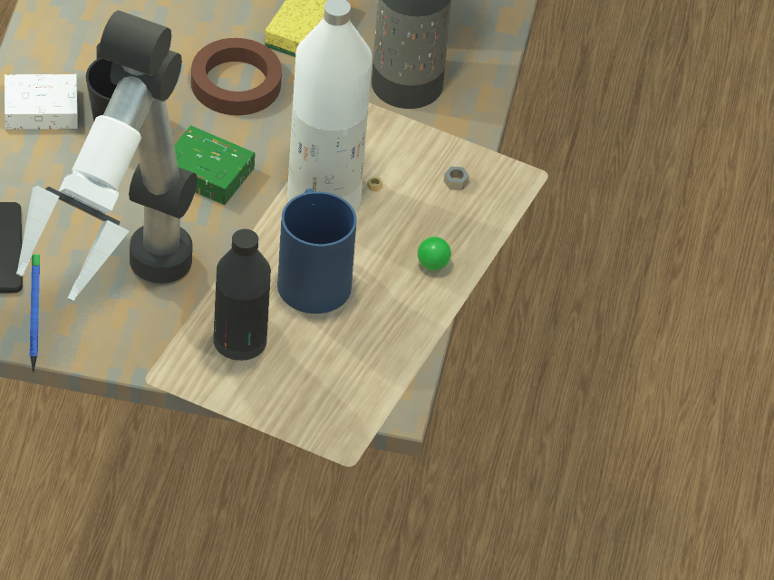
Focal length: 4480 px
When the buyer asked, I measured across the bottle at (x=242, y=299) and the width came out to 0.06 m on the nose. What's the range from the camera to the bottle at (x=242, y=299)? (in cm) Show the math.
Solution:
Physical span ≈ 6.0 cm (given)
Edges: (216, 293), (268, 296)
Apparent span = √((268 − 216)² + (296 − 293)²) = 52 px
Depth = focal length × physical span / apparent span = 4480 × 6.0 / 52 = 516.9 cm
